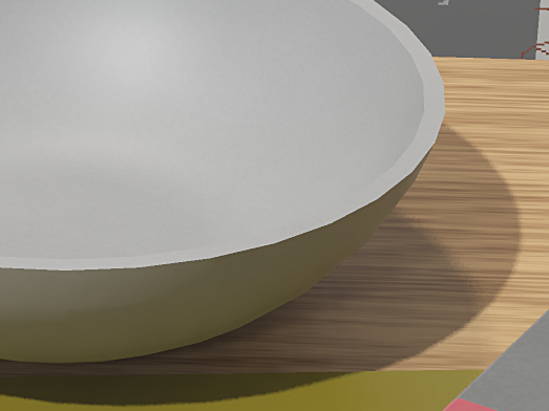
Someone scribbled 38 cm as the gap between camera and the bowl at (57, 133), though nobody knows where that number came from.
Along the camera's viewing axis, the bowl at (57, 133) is 54.2 cm out.
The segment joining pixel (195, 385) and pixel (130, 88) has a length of 7.2 cm.
